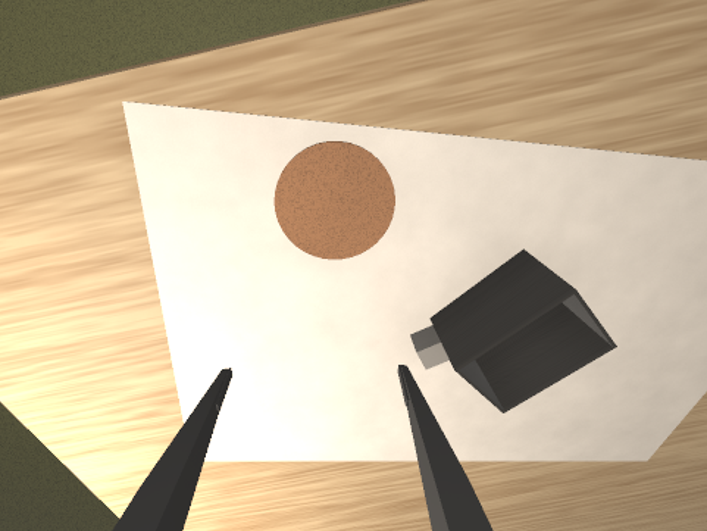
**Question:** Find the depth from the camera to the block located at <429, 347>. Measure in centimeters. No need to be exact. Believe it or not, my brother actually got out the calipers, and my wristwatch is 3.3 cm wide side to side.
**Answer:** about 28 cm

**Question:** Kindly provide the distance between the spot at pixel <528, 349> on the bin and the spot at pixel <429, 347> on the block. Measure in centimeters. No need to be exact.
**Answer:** about 8 cm

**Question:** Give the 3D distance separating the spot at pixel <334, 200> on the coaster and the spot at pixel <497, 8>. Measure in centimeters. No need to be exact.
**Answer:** about 15 cm

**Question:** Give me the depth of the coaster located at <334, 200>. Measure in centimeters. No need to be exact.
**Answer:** about 23 cm

